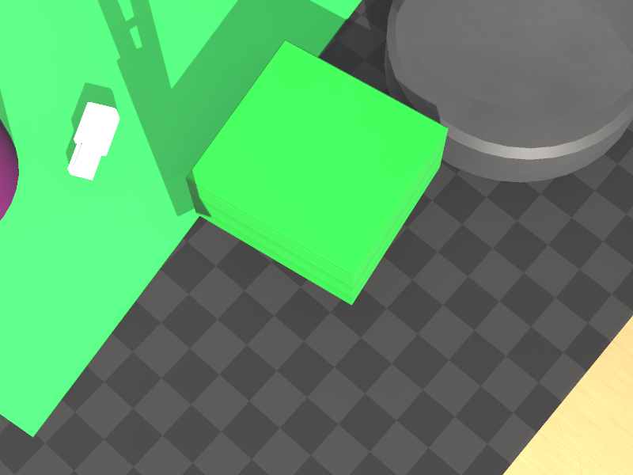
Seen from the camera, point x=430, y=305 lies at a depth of 547 millimeters.
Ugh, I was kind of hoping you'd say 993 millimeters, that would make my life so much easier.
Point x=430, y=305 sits 547 millimeters from the camera.
